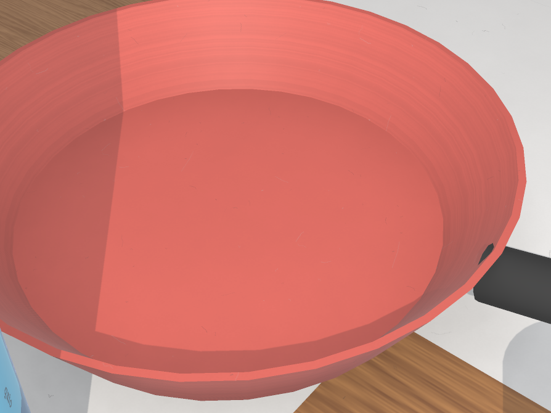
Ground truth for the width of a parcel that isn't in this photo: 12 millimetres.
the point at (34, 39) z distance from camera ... 1743 millimetres
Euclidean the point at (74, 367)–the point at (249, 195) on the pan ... 110 millimetres
